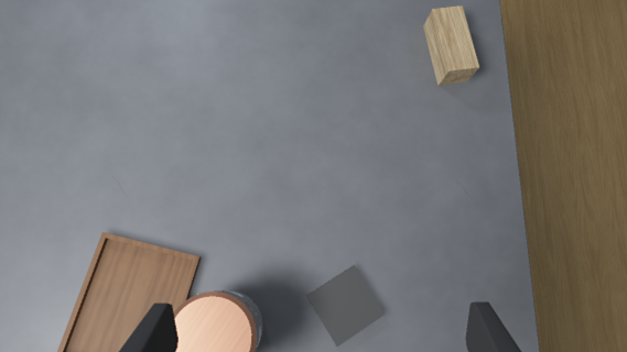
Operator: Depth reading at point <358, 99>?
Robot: 547 mm
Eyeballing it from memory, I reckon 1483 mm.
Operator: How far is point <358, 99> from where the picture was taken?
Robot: 547 mm
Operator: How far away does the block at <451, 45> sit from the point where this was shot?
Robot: 528 mm
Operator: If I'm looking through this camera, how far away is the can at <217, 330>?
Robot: 373 mm
